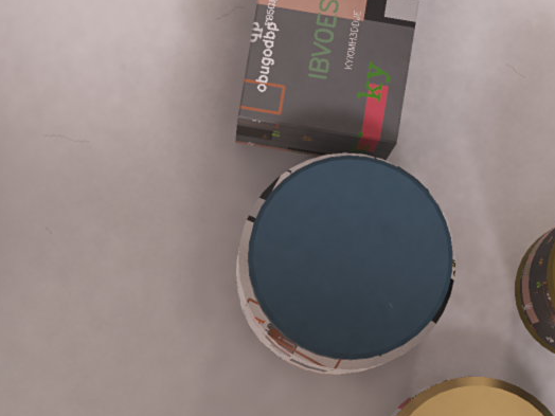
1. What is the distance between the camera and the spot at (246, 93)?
around 77.2 centimeters
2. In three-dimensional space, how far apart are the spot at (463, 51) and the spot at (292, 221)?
around 15.6 centimeters
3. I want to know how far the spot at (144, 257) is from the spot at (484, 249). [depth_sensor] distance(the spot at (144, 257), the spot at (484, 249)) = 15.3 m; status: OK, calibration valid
About 15.3 centimeters, going by the photo. Is 15.3 m a typo?
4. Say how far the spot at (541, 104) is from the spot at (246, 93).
around 15.3 centimeters
